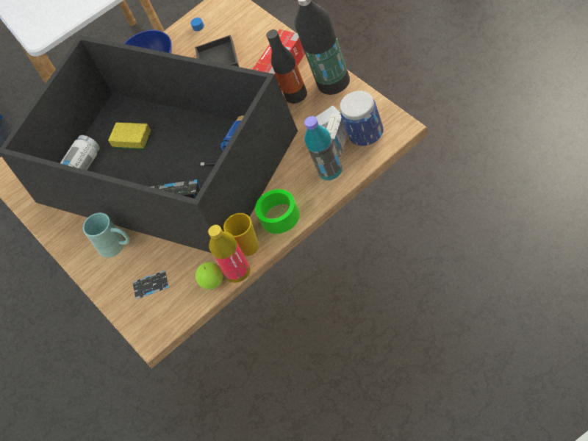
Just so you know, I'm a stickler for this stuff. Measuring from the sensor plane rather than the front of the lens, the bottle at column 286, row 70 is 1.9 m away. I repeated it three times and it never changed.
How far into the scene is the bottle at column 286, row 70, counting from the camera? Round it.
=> That's 1.9 m.
